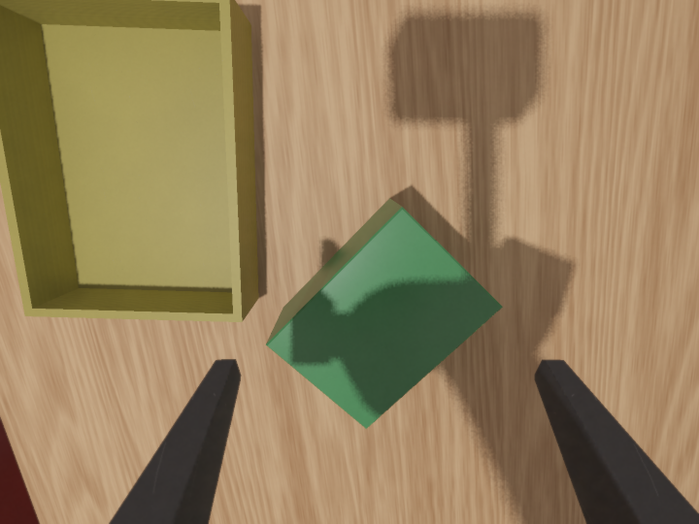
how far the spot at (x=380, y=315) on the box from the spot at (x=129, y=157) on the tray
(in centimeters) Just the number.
16.6

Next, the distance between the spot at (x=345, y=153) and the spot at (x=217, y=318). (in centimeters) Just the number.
11.5

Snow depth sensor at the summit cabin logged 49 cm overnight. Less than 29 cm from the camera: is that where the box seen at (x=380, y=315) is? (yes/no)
Yes.

